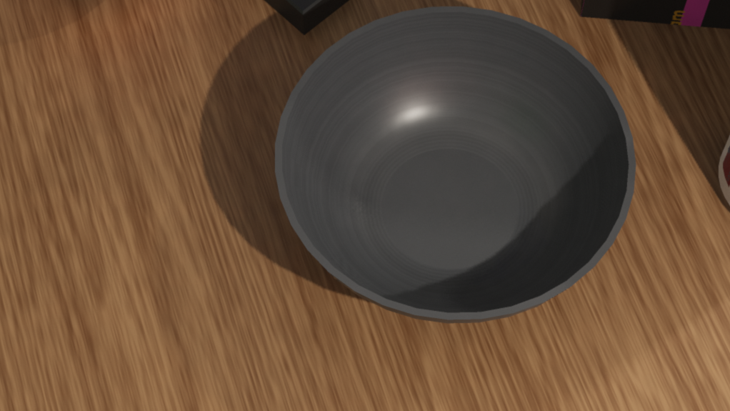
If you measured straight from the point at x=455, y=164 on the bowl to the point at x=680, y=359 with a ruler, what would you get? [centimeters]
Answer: 13.1 centimeters.
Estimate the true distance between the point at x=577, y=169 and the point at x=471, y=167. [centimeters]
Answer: 4.9 centimeters.
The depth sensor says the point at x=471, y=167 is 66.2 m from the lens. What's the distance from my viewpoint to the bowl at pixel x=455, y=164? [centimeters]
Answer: 66.3 centimeters.
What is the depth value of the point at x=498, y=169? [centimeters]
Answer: 66.2 centimeters.
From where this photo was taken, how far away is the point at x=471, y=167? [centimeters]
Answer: I think there's been a mix-up: it looks like 66.2 centimeters, not 66.2 m.
